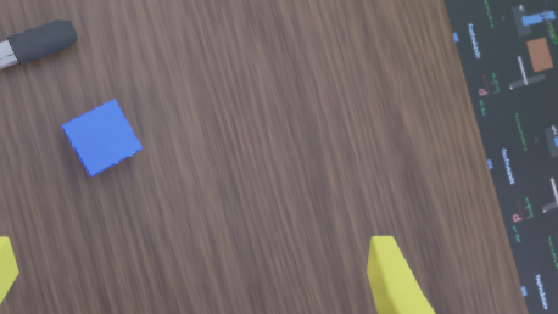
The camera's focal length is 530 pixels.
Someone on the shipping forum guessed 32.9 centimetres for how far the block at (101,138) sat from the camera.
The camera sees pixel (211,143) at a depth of 32.4 centimetres.
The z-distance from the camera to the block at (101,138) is 27.2 centimetres.
